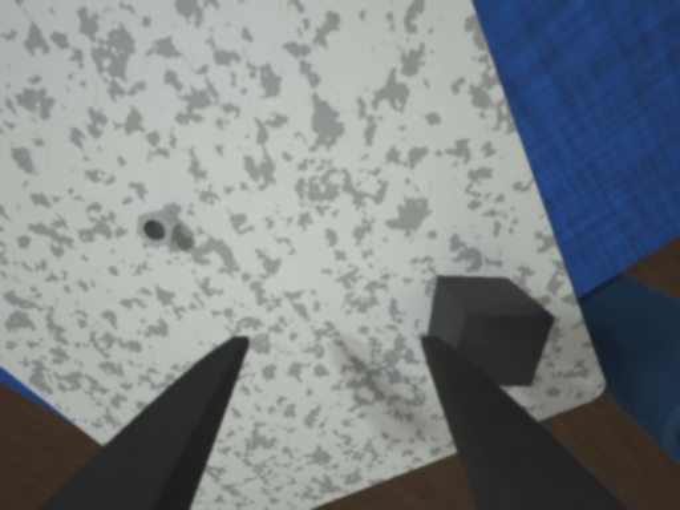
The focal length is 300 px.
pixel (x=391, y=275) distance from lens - 6.4 inches.
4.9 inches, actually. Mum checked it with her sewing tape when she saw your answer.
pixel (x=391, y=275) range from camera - 4.9 inches.
